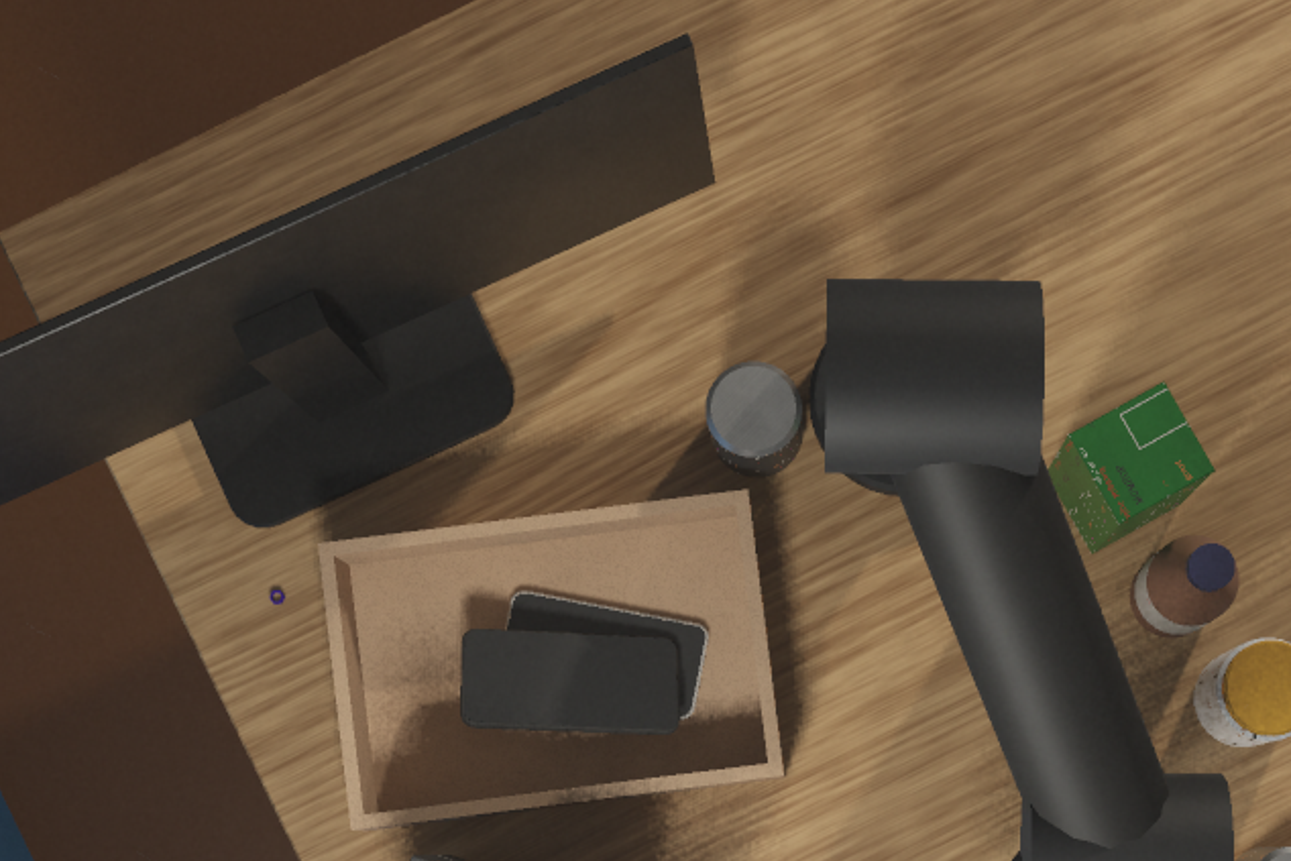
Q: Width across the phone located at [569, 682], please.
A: 0.07 m
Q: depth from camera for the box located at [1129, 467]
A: 2 m
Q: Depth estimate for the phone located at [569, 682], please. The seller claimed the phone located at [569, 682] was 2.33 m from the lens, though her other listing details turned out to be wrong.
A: 2.15 m
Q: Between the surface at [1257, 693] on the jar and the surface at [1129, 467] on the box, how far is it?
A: 0.18 m
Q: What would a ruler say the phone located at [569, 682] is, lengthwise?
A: 0.15 m
